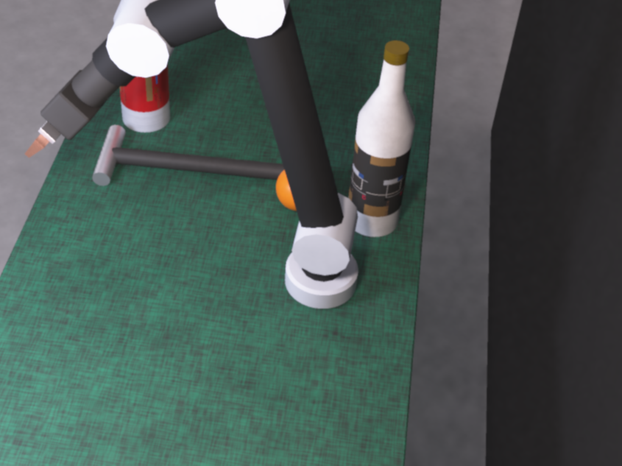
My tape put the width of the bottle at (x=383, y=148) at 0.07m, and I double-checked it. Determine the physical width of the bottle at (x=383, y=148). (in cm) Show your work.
True size ≈ 7.0 cm (your figure)
Answer: 7.0 cm
